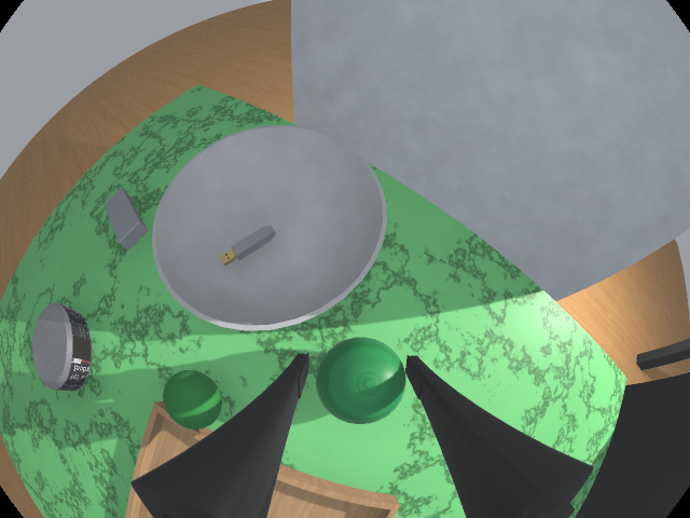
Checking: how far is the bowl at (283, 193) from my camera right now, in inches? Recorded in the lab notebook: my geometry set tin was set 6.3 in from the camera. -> 9 in.
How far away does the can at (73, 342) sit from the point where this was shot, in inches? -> 4.9 in.
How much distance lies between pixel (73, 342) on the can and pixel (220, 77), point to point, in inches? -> 84.6 in.
